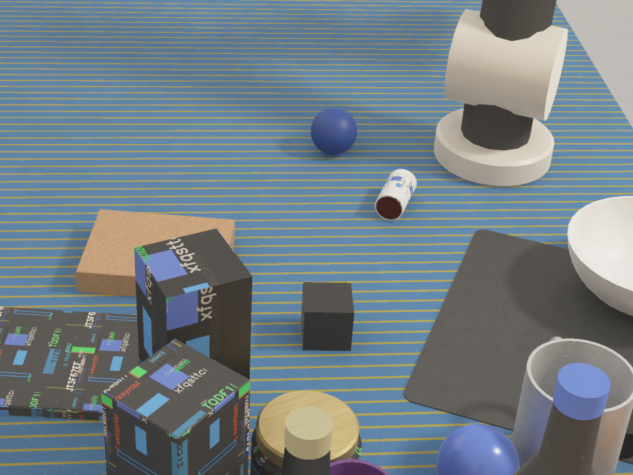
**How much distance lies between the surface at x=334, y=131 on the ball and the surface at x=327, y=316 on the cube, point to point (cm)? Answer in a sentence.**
The distance from the surface at x=334, y=131 on the ball to the surface at x=327, y=316 on the cube is 35.2 cm.

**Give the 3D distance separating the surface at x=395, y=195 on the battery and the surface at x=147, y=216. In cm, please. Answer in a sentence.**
Between the surface at x=395, y=195 on the battery and the surface at x=147, y=216, the distance is 27.6 cm.

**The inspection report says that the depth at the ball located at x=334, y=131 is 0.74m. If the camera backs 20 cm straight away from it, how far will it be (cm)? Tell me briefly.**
It works out to 94 cm.

